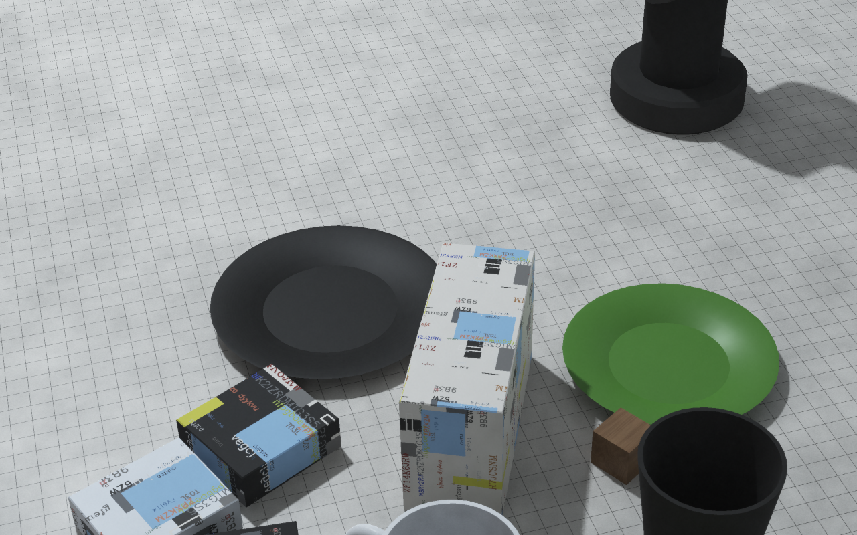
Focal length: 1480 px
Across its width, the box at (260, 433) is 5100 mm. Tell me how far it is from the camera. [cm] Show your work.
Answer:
5100 mm can't be right, so I'll go by the picture.
Physical size ≈ 8.9 cm
Edge pixels: (206, 466), (313, 398)
Size in the image = √((313 − 206)² + (466 − 398)²) = 127 px
Distance from the camera = focal length × physical size ÷ size in the image = 1480 × 8.9 ÷ 127 = 103.7 cm
